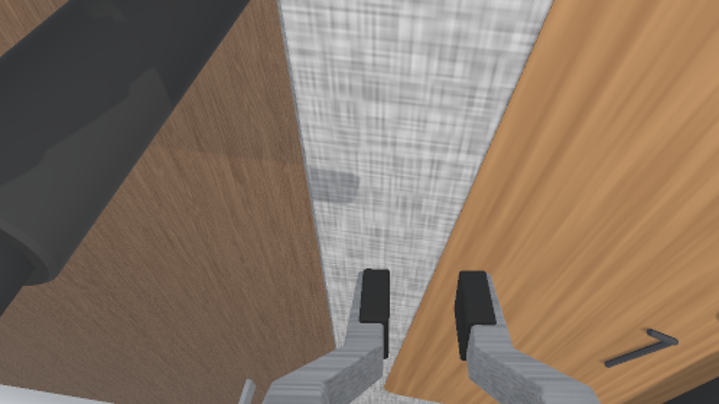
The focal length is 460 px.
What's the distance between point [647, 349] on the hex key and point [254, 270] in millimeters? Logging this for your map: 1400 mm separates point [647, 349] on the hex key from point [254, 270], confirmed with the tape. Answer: 1400
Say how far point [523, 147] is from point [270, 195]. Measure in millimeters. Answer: 1089
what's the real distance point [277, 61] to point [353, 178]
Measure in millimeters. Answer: 774
